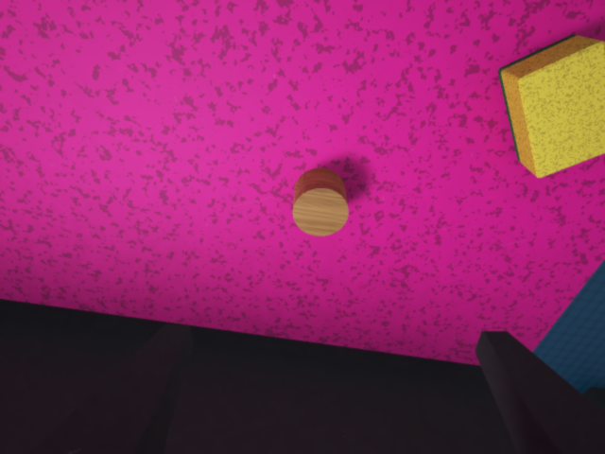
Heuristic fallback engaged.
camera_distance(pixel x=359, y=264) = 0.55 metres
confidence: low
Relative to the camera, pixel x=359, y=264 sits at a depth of 0.445 metres.
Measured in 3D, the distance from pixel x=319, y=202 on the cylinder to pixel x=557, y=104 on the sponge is 0.204 metres.
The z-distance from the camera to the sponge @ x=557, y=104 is 0.303 metres.
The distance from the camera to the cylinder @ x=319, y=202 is 0.352 metres.
